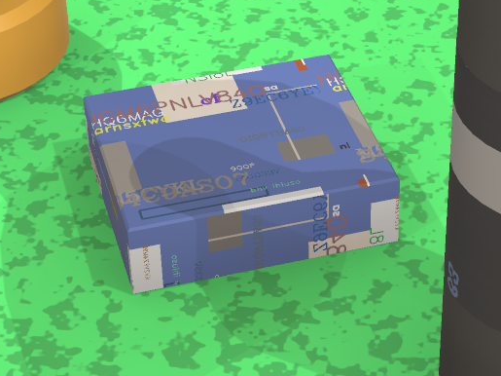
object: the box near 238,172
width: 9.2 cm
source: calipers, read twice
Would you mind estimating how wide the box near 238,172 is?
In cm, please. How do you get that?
Real span = 9.2 cm (given)
So the width is 9.2 cm.
